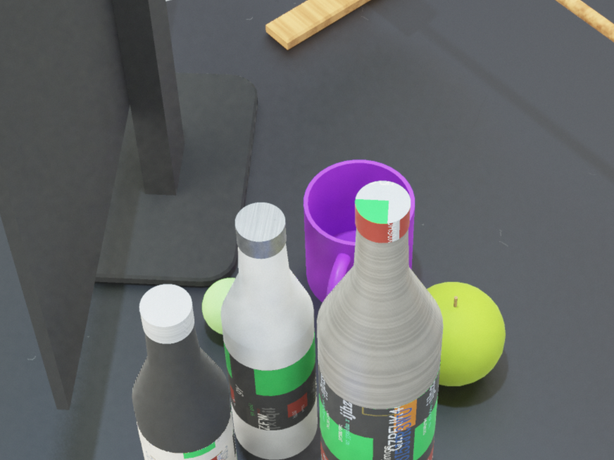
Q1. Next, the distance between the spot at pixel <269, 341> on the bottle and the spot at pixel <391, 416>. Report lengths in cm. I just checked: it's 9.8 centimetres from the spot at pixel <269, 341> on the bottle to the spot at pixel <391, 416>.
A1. 9.8 centimetres.

